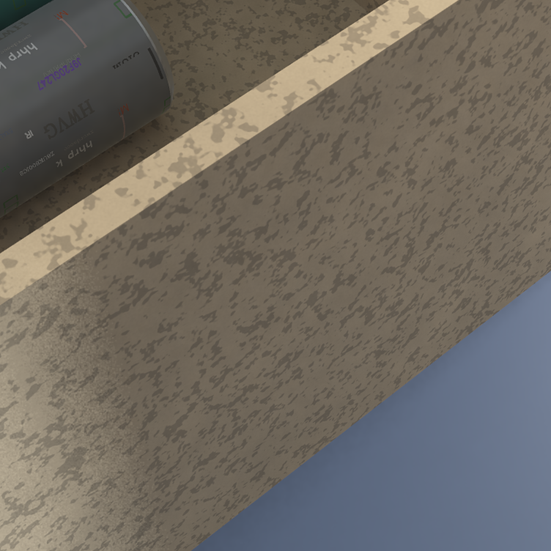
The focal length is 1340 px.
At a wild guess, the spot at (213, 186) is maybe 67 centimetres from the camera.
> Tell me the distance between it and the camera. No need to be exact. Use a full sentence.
The spot at (213, 186) is at a depth of 34 centimetres.
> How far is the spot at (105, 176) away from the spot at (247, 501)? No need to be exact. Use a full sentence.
Taking depth into account, the spot at (105, 176) and the spot at (247, 501) are 17 centimetres apart.
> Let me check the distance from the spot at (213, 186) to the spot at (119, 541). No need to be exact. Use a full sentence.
Measured point to point, the spot at (213, 186) and the spot at (119, 541) are 17 centimetres apart.
